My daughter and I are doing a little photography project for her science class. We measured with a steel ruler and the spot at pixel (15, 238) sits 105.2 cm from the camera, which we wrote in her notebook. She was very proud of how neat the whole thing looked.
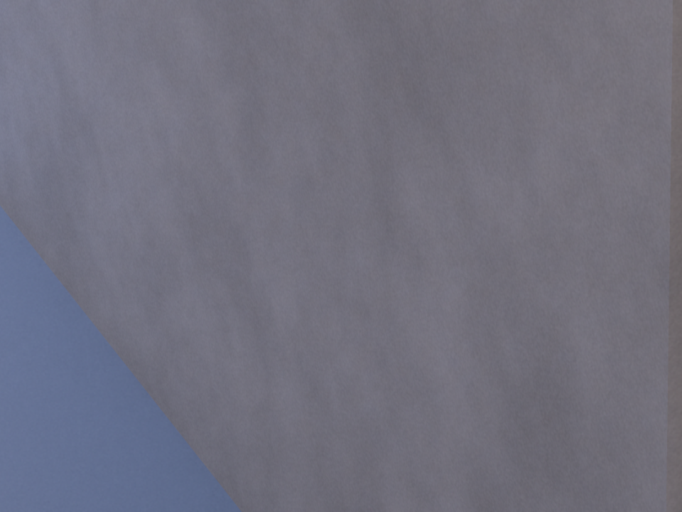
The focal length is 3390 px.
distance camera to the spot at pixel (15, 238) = 105.2 cm
